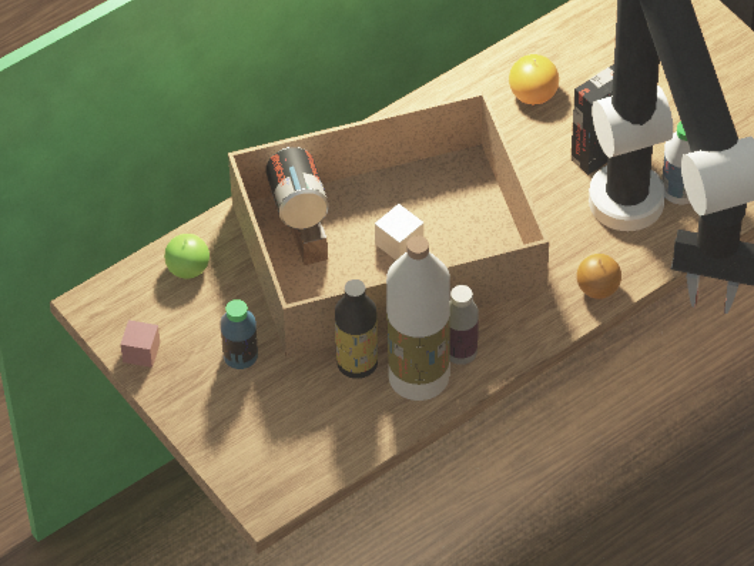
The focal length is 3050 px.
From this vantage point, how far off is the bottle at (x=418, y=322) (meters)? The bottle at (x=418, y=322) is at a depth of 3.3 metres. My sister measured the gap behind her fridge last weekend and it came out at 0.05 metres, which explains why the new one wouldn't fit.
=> 3.3
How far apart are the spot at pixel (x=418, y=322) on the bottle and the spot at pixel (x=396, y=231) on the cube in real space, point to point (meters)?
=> 0.23
